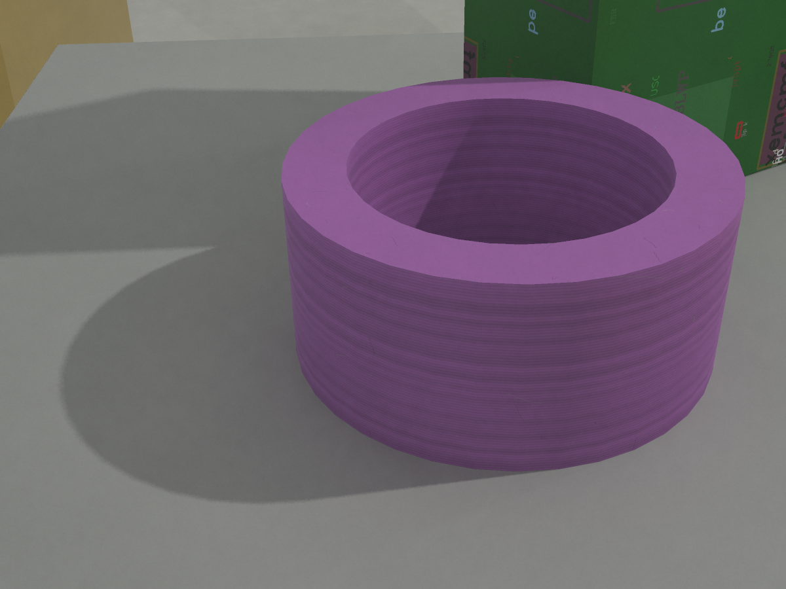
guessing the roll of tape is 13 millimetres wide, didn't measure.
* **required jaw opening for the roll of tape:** 98 millimetres
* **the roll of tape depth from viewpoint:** 202 millimetres
